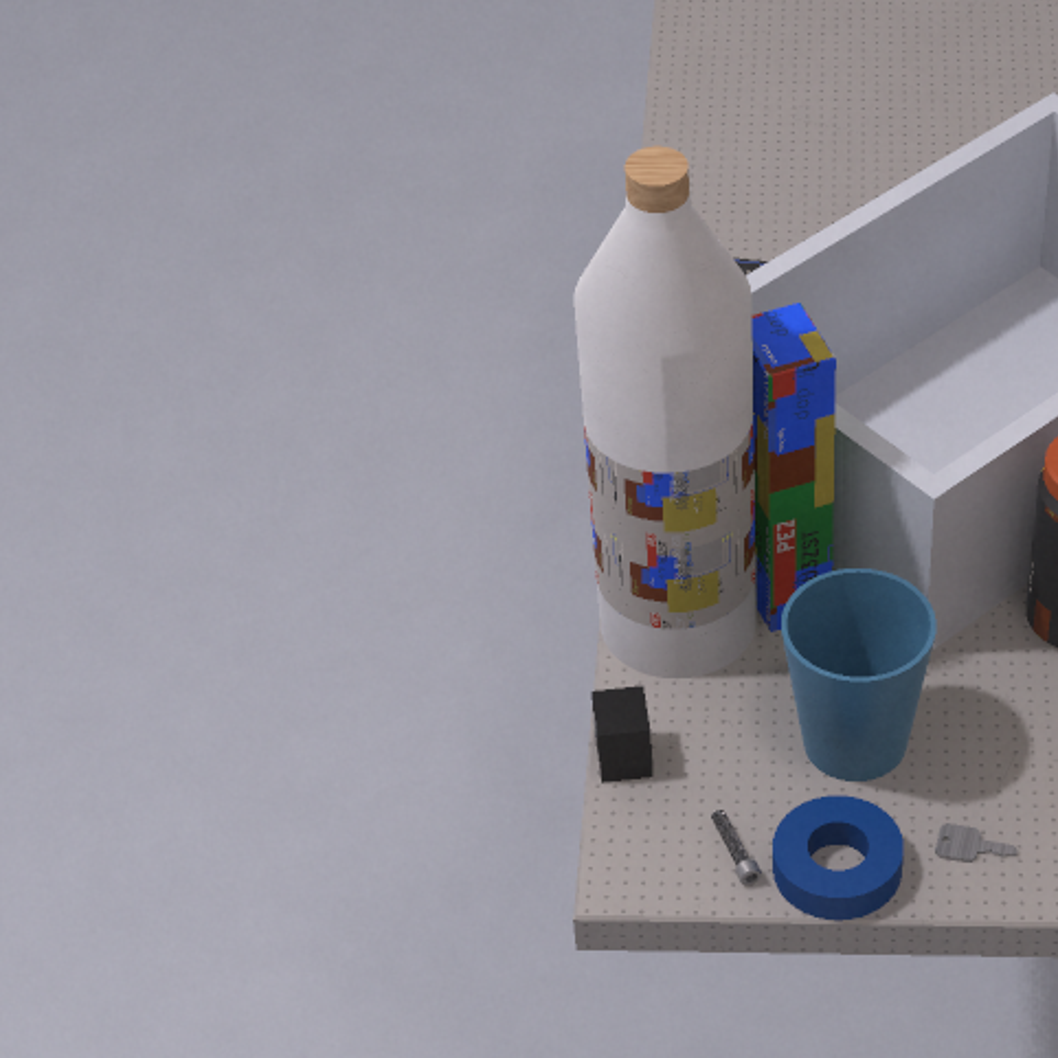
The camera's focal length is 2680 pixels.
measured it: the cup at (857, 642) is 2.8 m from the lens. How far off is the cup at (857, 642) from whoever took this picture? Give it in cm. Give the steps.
Distance = 280.0 cm (your figure)
No estimate is needed, so the answer is 280.0 cm.
